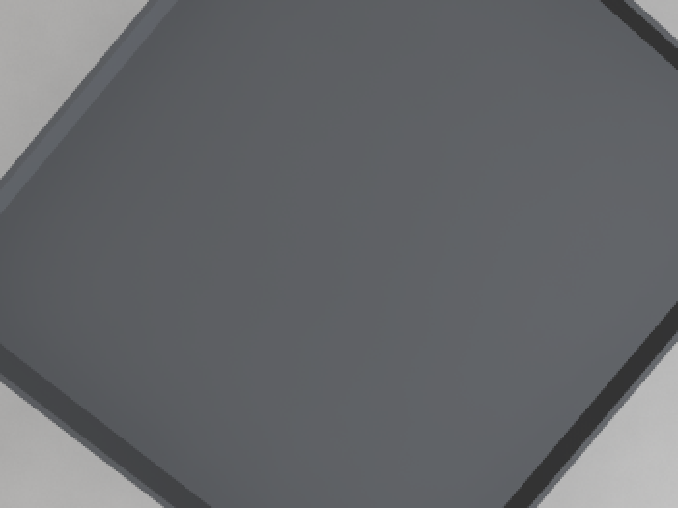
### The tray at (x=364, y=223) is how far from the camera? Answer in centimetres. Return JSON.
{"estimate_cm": 32.2}

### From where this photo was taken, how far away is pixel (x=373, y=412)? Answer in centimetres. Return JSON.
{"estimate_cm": 32.9}

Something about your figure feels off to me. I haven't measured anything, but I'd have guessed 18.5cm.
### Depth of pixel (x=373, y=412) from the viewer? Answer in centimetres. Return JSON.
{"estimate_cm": 32.9}

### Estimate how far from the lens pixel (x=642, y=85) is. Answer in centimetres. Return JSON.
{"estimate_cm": 31.4}

